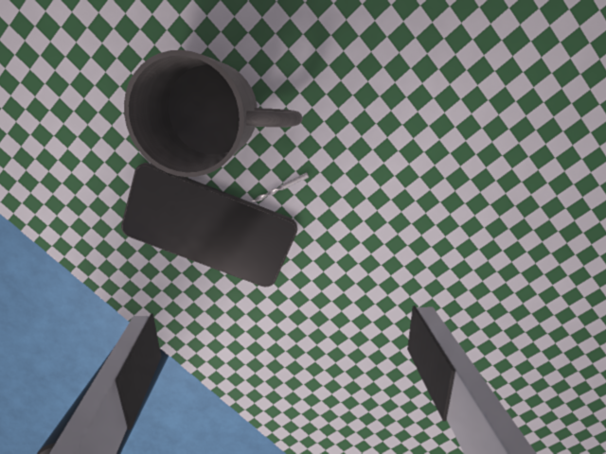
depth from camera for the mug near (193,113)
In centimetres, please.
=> 29.3
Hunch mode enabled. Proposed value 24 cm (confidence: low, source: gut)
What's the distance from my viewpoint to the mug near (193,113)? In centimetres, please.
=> 29.3
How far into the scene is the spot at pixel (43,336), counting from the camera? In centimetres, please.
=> 113.7
